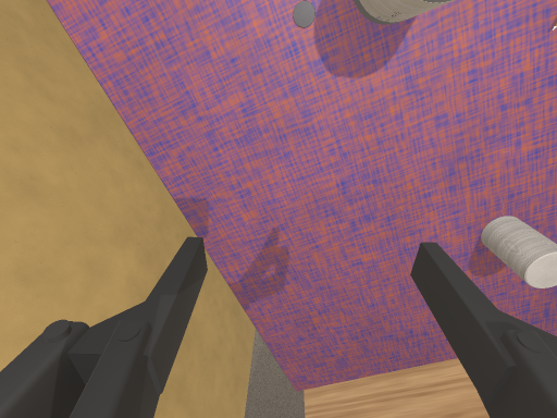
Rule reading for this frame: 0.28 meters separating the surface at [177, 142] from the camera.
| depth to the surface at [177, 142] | 0.28 meters |
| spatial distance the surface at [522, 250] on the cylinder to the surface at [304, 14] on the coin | 0.295 meters |
